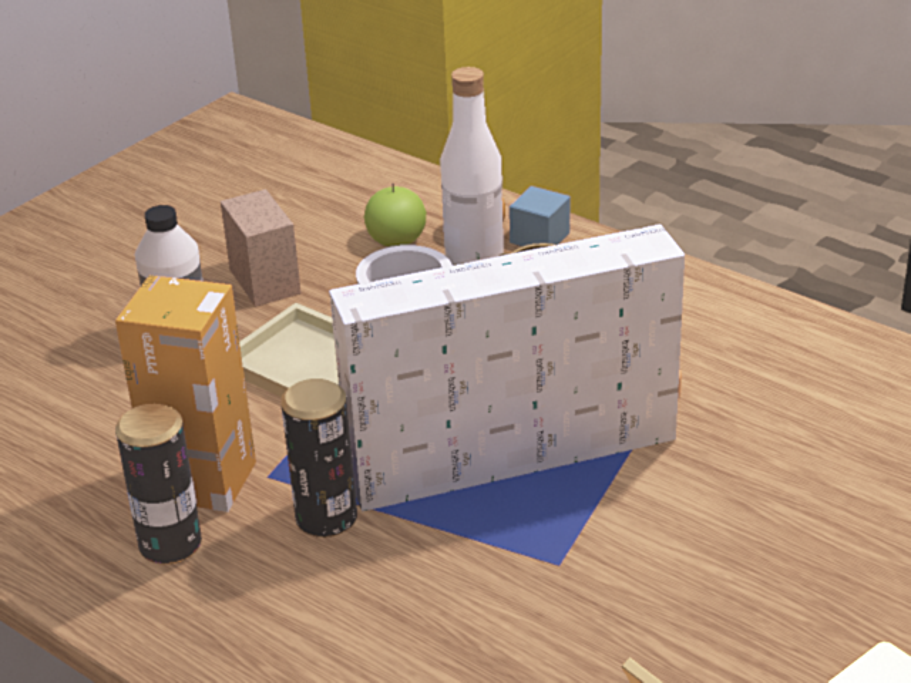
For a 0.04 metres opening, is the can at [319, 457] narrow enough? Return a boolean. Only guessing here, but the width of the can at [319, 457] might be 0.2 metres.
False
